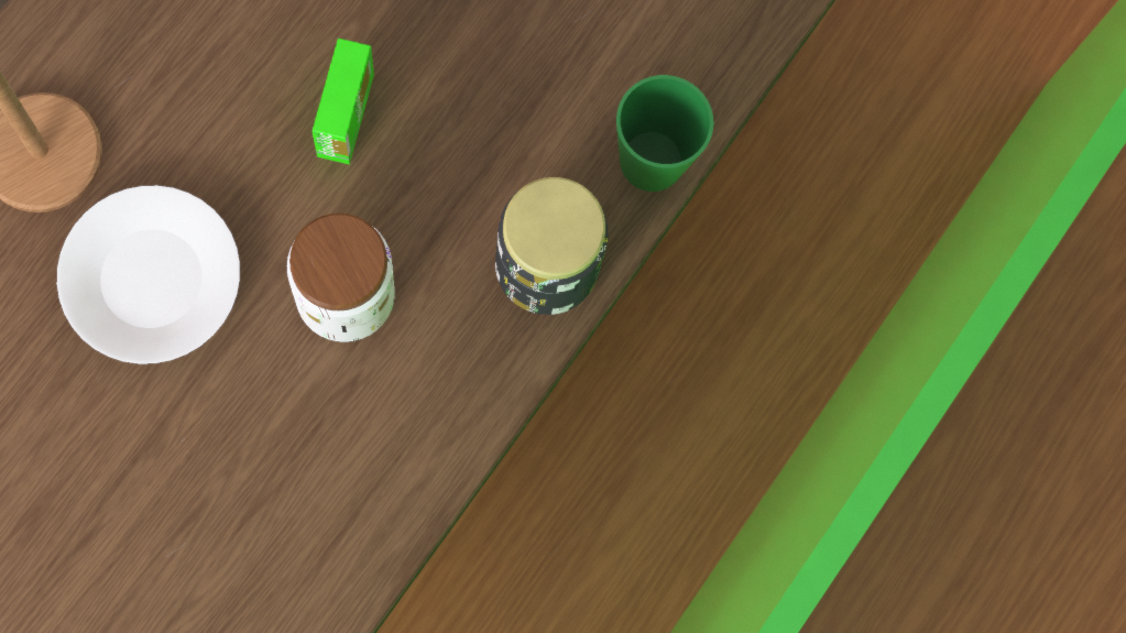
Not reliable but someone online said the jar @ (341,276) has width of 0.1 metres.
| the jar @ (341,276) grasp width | 0.08 metres |
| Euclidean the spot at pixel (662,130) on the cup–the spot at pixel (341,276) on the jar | 0.32 metres |
